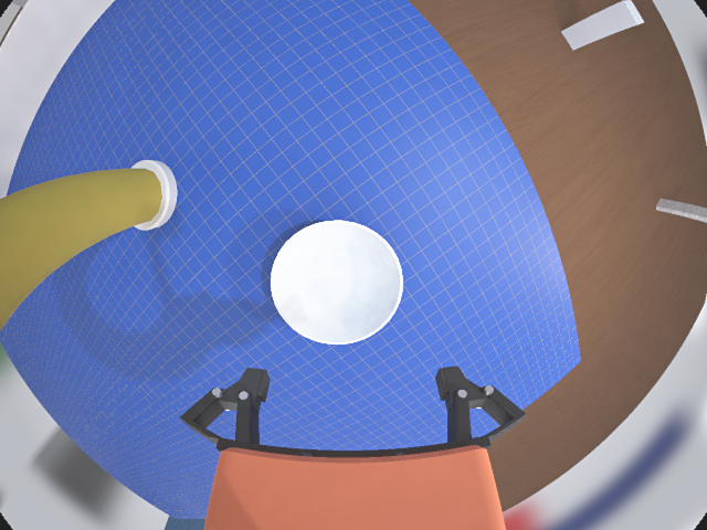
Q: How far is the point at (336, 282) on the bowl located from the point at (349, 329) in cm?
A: 5.9 centimetres
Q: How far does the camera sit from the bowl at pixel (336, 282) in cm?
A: 31.6 centimetres
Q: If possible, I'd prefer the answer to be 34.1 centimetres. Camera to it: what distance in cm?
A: 31.6 centimetres
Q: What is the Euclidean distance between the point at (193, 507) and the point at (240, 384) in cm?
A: 99.9 centimetres
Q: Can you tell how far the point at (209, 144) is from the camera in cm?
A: 26.4 centimetres
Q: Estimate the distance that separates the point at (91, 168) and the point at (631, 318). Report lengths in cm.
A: 297.9 centimetres
